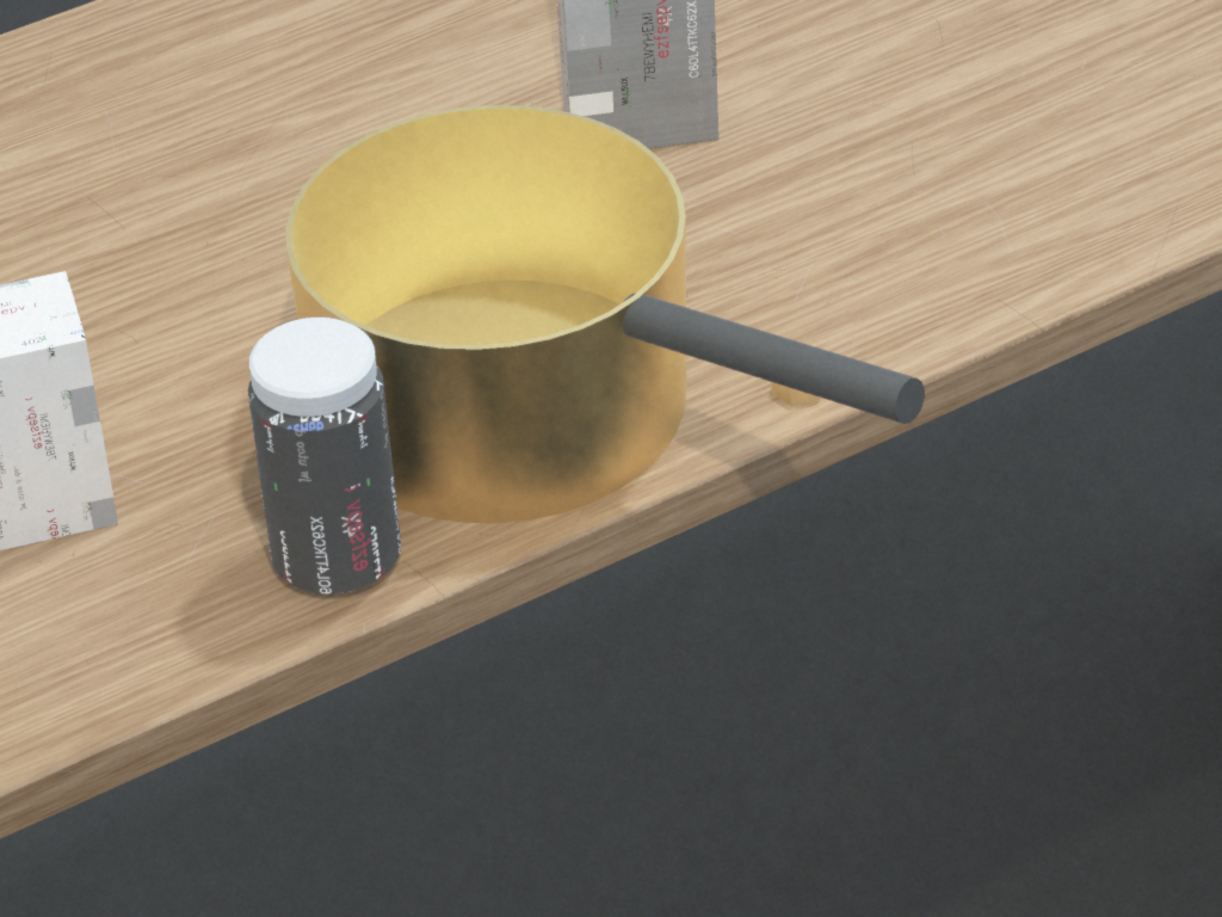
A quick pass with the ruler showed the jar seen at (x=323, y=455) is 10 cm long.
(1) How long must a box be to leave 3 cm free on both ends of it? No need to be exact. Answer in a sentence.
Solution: It works out to 16 cm.
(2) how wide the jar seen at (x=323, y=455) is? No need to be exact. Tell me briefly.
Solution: 5 cm wide.
